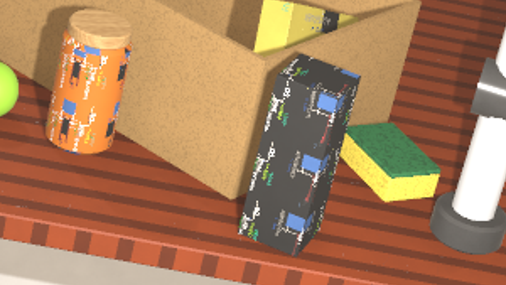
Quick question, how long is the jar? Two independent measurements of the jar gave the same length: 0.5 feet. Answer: 0.5 feet.
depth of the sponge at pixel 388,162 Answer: 6.7 feet.
